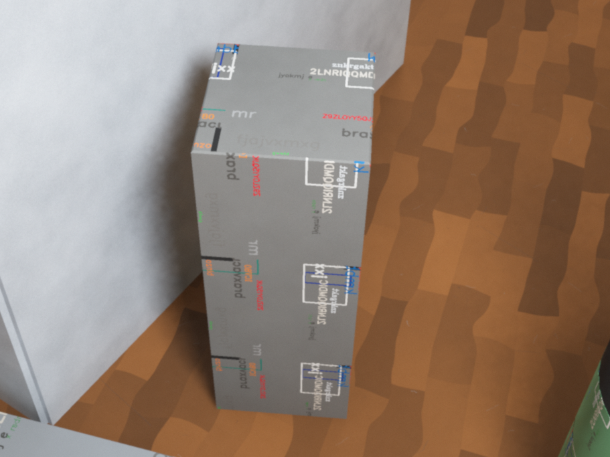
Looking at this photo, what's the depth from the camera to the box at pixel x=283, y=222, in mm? The box at pixel x=283, y=222 sits about 394 mm away.
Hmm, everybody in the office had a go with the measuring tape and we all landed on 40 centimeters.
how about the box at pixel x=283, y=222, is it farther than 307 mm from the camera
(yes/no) yes
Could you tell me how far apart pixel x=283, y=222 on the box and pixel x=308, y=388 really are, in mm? Straight line: 130 mm.
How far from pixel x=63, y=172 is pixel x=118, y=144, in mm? I get 37 mm.
